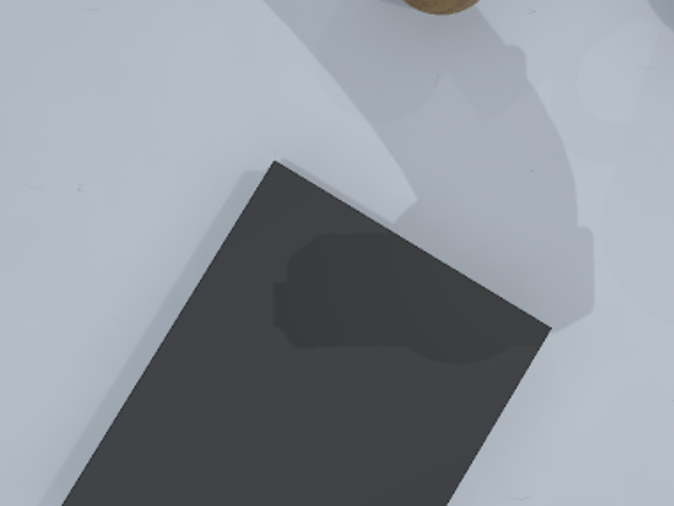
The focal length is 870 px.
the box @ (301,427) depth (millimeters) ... 375
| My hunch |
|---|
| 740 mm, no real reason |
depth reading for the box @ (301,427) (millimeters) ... 375
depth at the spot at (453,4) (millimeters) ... 411
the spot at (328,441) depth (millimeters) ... 376
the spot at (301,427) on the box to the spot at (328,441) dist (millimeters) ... 13
